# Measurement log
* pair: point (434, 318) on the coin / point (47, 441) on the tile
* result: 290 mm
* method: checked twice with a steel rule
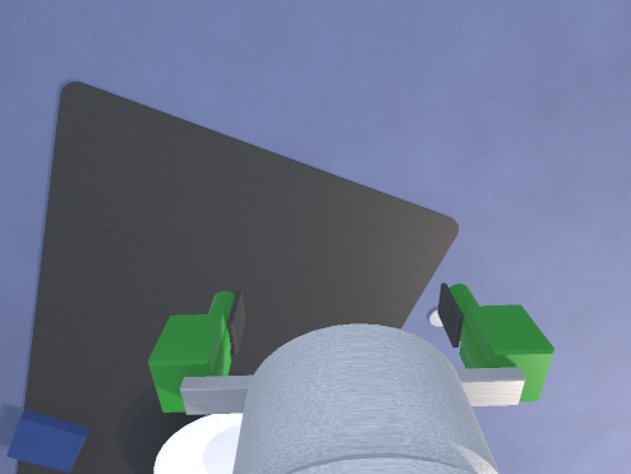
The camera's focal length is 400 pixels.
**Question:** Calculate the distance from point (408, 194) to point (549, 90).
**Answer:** ~88 mm.

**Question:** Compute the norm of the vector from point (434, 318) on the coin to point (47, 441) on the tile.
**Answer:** 290 mm.

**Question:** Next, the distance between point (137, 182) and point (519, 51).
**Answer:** ~206 mm.

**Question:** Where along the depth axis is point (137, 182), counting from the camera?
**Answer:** ~217 mm.

